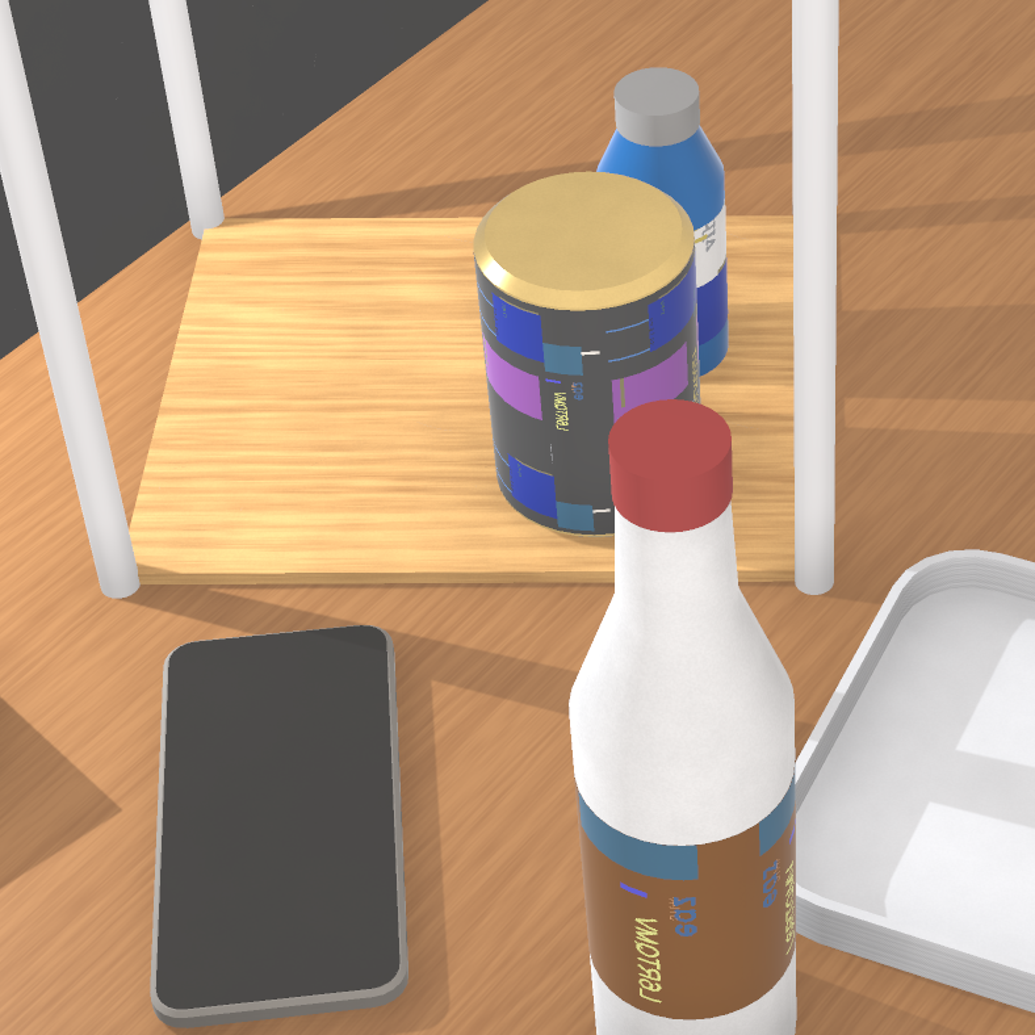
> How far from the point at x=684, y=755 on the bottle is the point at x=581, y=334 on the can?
24 cm
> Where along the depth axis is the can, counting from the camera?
91 cm
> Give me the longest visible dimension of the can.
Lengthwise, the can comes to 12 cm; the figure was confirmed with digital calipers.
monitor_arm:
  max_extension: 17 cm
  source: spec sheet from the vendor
12 cm
